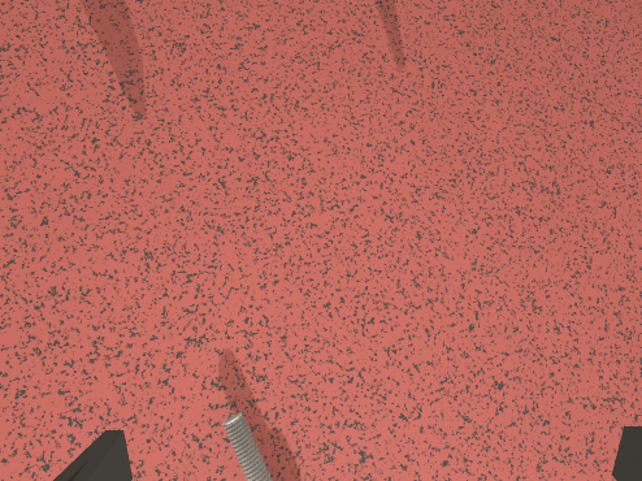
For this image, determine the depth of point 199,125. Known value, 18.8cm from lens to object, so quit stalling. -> 18.8cm
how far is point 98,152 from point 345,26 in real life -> ~14.3cm
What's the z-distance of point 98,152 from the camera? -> ~18cm
